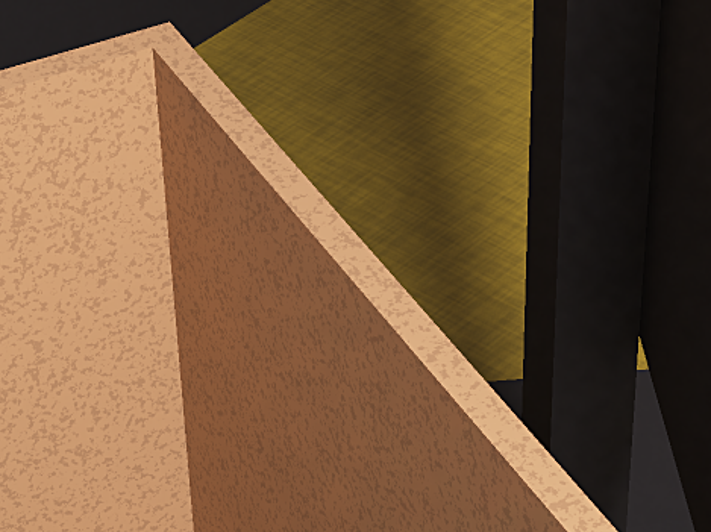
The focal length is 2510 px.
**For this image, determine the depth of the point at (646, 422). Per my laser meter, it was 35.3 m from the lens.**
It looks closer to 35.3 inches, so I'd double-check that 35.3 m.

